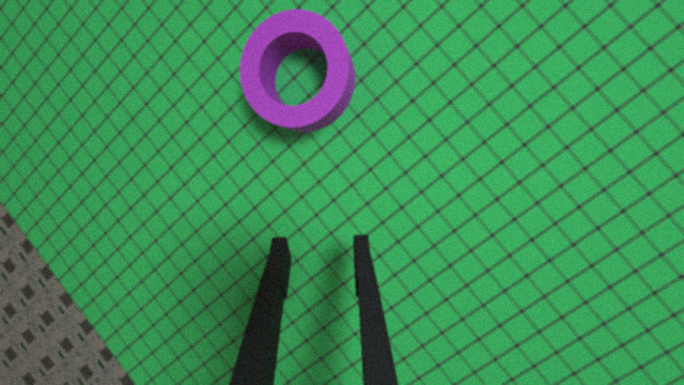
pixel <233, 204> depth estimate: 16.9 cm
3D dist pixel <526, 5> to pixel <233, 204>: 16.9 cm
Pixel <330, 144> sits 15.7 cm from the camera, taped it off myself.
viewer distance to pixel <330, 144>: 15.7 cm
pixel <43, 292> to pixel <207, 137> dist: 185.6 cm
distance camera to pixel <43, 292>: 141.4 cm
